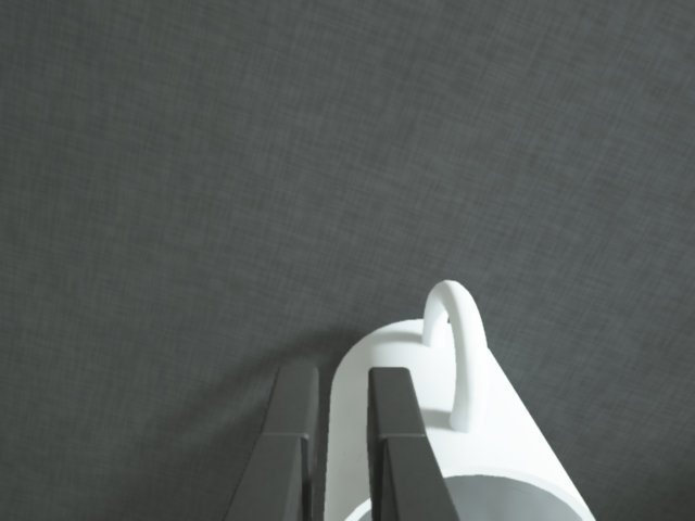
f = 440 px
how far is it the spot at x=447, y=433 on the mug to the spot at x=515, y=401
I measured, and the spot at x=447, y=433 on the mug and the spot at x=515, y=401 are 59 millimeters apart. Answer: 59 millimeters
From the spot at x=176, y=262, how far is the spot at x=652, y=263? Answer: 281 millimeters
